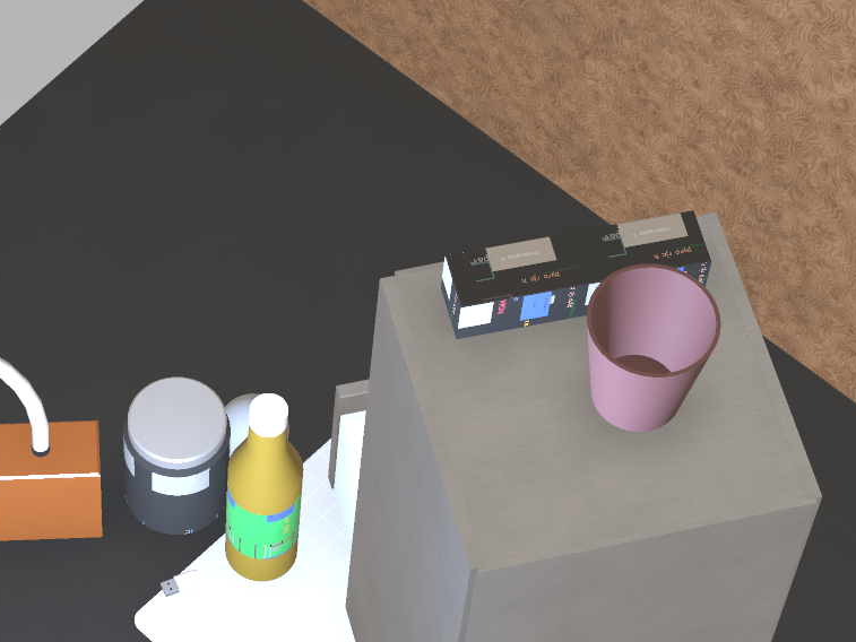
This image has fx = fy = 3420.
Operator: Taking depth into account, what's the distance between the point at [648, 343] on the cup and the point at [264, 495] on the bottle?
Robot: Close to 0.46 m.
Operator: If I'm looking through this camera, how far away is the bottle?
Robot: Approximately 2.7 m.
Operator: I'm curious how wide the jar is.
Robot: Approximately 0.09 m.
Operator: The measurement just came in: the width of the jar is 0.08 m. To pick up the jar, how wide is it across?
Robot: No need to estimate: it's 0.08 m.
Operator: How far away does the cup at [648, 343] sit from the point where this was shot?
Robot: The camera is 2.19 m from the cup at [648, 343].
